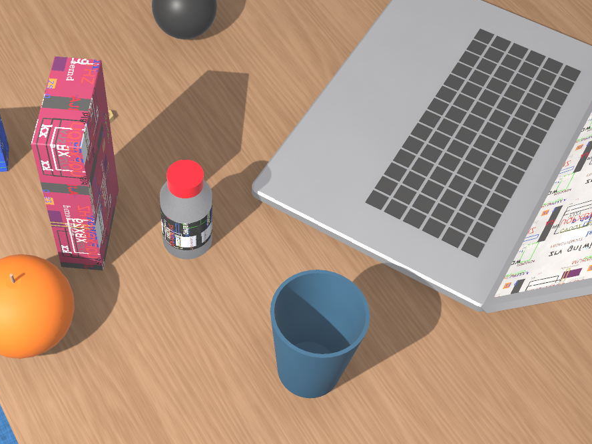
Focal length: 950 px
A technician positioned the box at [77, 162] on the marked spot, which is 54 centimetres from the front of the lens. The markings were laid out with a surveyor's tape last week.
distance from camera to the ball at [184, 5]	72.6 centimetres.
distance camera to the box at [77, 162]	54 centimetres.
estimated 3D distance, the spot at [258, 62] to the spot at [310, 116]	7.5 centimetres.
